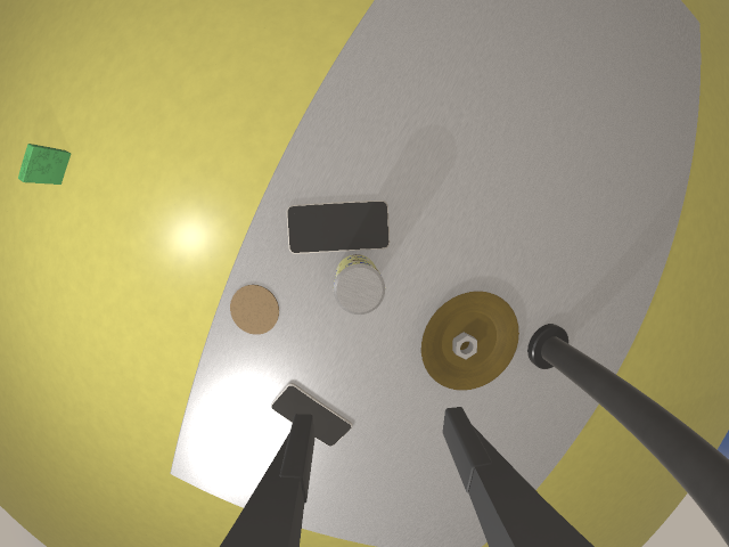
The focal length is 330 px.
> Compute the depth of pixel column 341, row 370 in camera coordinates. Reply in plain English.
About 56.3 centimetres.
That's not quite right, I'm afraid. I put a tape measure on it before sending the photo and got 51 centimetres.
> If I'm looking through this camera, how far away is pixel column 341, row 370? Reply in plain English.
It's 51 centimetres, as stated.
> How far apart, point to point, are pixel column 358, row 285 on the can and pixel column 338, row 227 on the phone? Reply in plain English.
12.3 centimetres
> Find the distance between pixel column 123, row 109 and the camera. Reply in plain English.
The depth is 97.1 centimetres.
